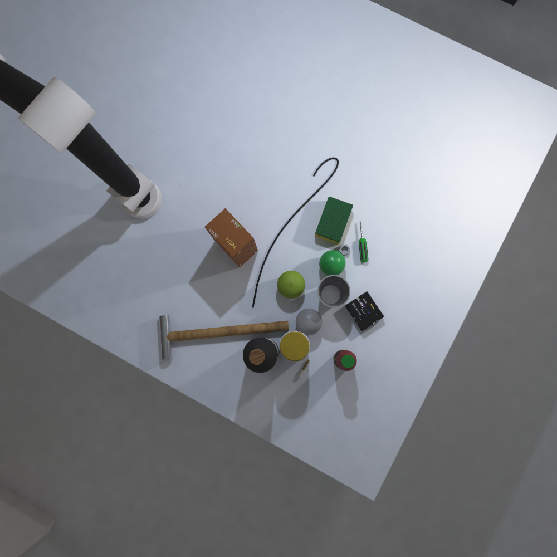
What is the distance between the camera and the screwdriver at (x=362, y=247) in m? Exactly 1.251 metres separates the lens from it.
1.251 metres
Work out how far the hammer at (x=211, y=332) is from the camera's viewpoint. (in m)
1.226 metres
